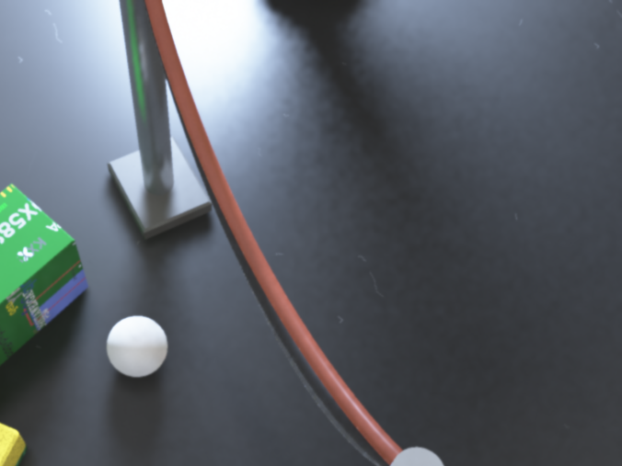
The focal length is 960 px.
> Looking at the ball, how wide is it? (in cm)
About 4.1cm.
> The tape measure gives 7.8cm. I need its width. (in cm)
7.8cm.
